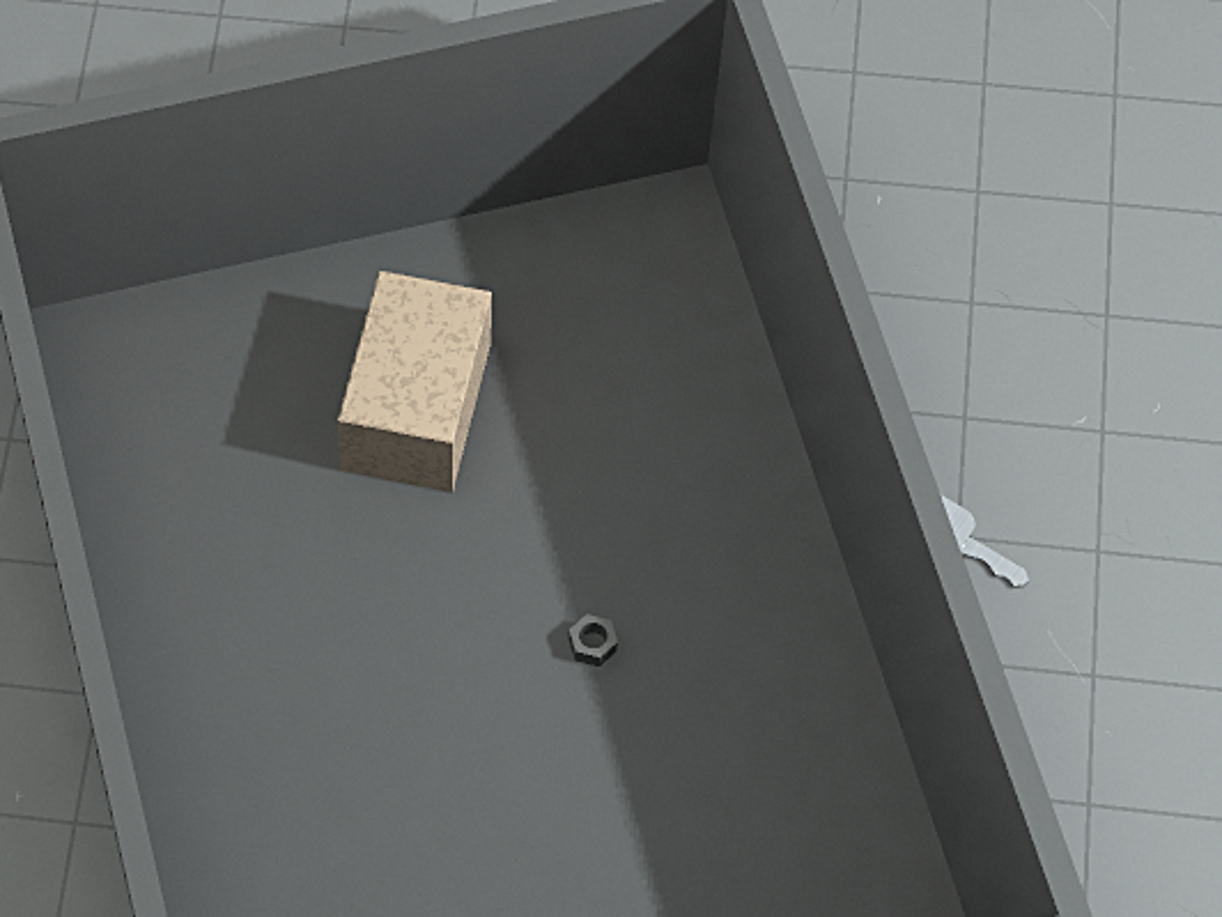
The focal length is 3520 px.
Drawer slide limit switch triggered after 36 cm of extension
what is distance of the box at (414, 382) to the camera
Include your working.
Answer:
Real size ≈ 4.8 cm
Endpoints: (354, 365), (476, 397)
Apparent size = sqrt((476 - 354)^2 + (397 - 365)^2) = 126 px
Distance = focal length * real size / apparent size = 3520 * 4.8 / 126 = 134.1 cm
